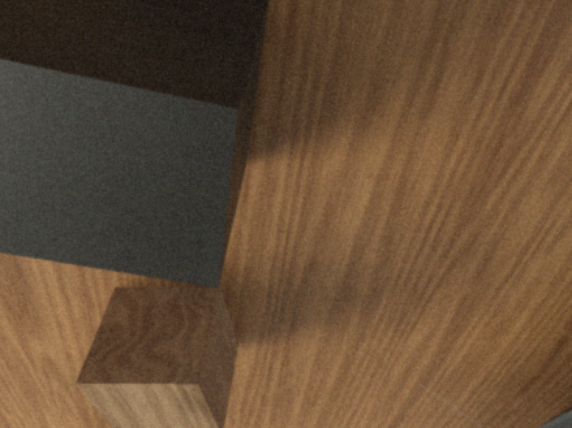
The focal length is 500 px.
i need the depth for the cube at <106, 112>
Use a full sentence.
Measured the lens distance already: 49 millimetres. The z-distance from the camera to the cube at <106, 112> is 49 millimetres.
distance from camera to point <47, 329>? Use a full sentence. The distance from the camera to point <47, 329> is 125 millimetres.
